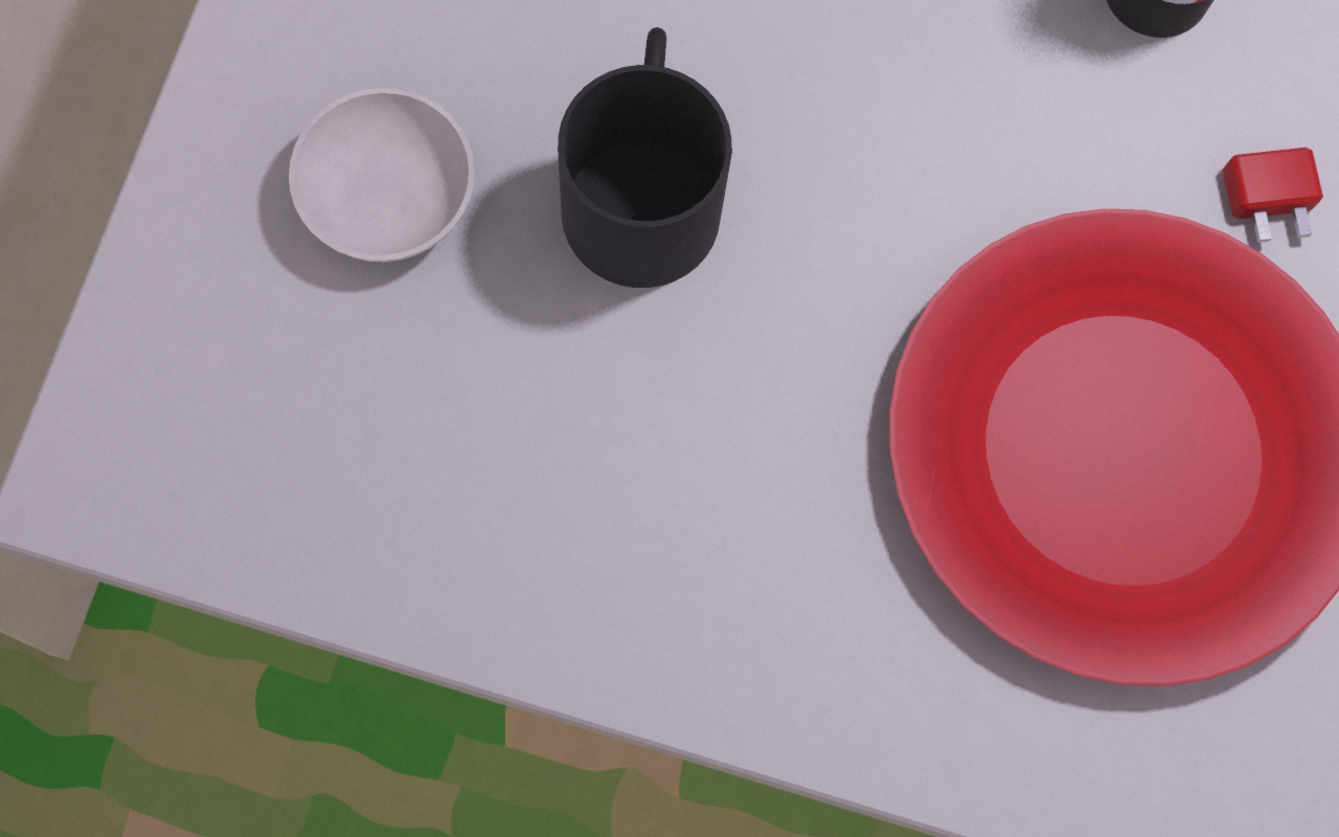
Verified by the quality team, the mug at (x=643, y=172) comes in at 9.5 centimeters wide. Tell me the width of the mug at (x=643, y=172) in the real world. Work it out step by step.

Real size ≈ 9.5 cm (as stated)
No estimate is needed, so the answer is 9.5 cm.
